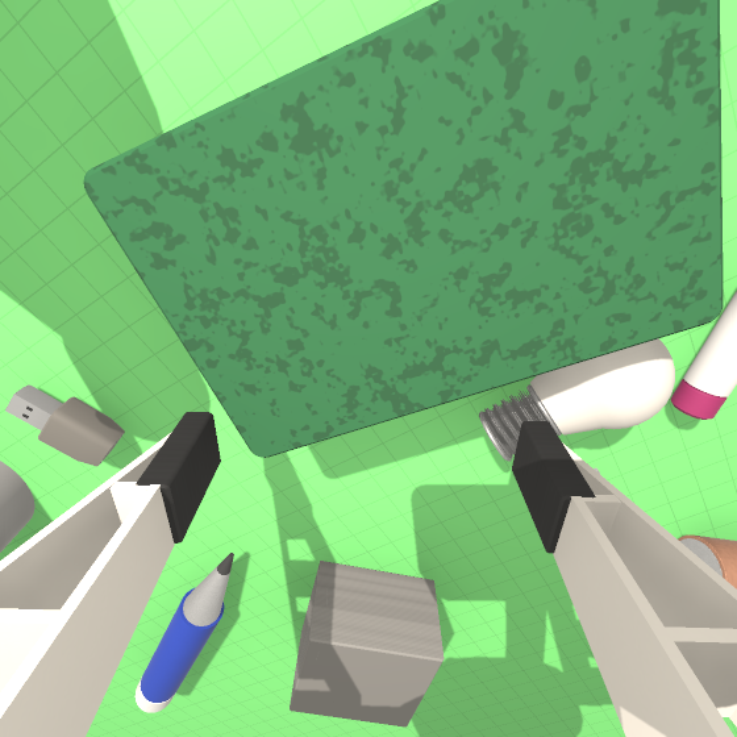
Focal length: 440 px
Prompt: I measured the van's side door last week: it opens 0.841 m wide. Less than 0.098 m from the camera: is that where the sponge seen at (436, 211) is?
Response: yes

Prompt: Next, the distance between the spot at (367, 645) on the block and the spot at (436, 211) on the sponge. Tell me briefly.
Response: Approximately 0.145 m.

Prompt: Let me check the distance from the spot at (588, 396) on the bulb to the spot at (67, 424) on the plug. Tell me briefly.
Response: I'd say 0.15 m.

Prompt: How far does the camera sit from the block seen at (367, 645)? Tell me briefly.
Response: The block seen at (367, 645) sits about 0.151 m away.

